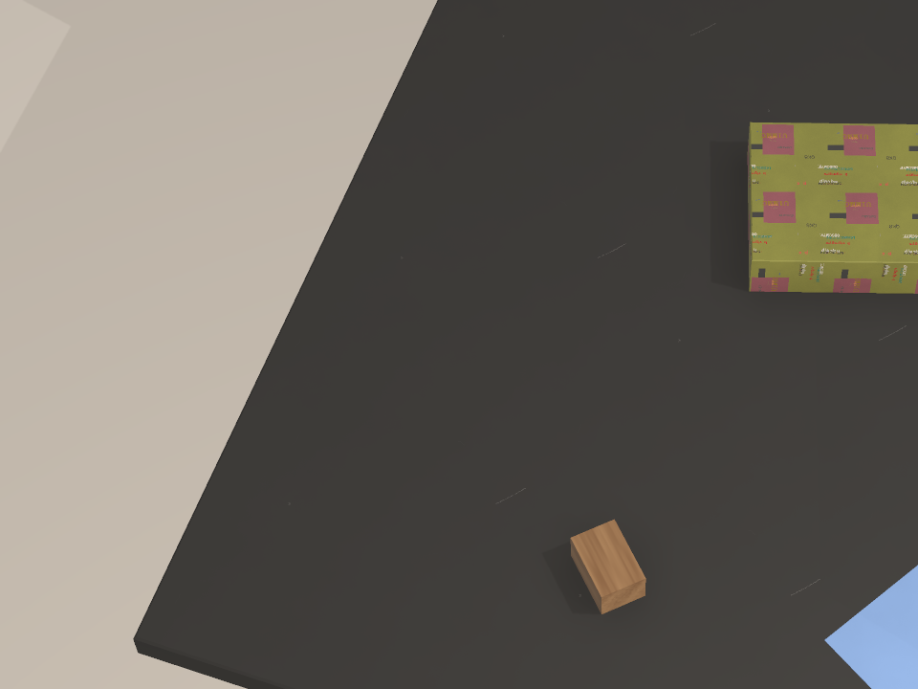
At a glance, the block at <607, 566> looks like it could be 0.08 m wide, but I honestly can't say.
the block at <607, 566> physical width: 0.04 m
